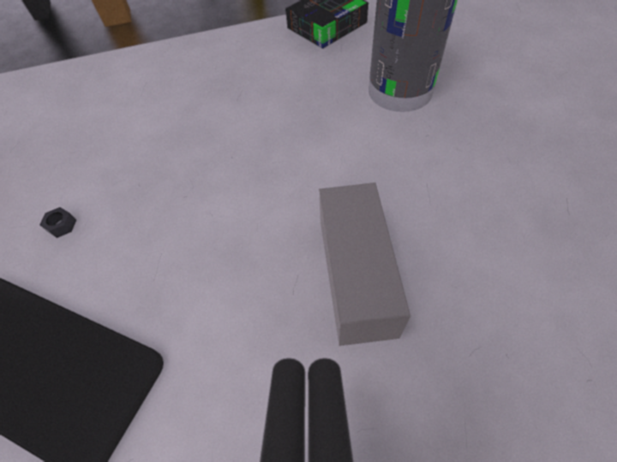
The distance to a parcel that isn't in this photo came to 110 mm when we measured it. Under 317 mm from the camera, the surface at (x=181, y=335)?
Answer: yes
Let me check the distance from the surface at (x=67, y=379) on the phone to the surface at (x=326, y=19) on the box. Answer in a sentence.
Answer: The surface at (x=67, y=379) on the phone and the surface at (x=326, y=19) on the box are 380 mm apart.
